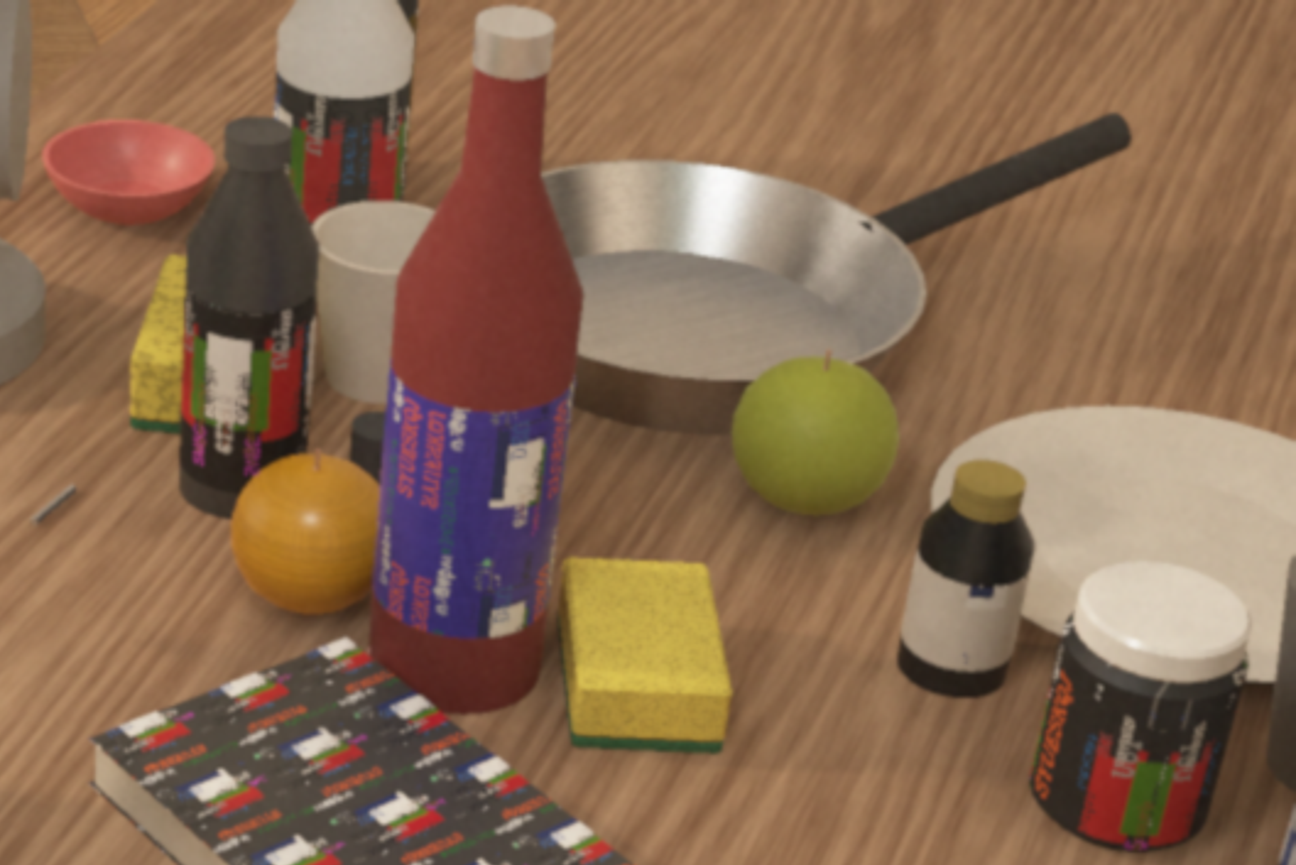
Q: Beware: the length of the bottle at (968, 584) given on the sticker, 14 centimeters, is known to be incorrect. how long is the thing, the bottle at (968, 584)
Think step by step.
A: Distance ≈ 130.9 cm
Opposite edges: (946, 694), (993, 461)
Size in the image = sqrt((993 - 946)^2 + (694 - 461)^2) = 238 px
Focal length ≈ 3040 px
Physical size = distance * size in the image / focal length = 130.9 * 238 / 3040 = 10.2 cm
